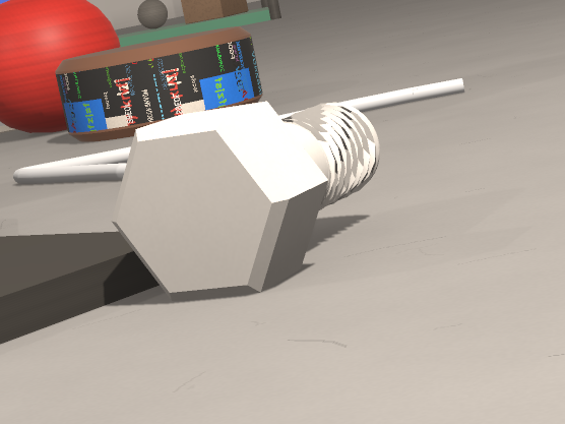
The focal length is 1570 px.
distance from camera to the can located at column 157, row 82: 0.638 m
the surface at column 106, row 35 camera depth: 0.745 m
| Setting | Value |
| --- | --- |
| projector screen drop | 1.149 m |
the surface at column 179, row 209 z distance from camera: 0.273 m
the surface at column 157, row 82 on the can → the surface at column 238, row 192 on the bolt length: 0.377 m
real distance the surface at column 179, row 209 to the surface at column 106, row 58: 0.379 m
